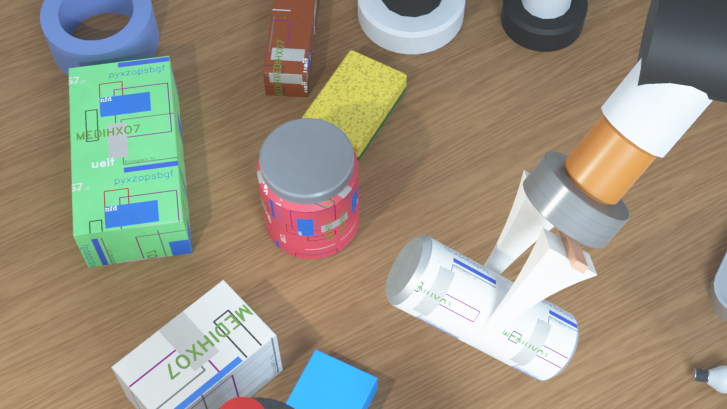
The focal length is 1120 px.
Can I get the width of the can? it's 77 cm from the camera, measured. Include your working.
Depth ~ 77.0 cm (your figure)
Opposite edges: (465, 342), (501, 275)
Size in the image = sqrt((501 - 465)**2 + (342 - 275)**2) = 76 px
Real size = depth * size in the image / focal length = 77.0 * 76 / 1120 = 5.2 cm
